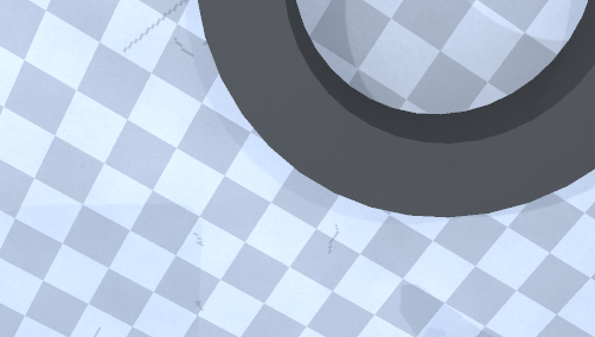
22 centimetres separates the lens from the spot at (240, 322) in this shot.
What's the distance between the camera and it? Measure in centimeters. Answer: 22 centimetres
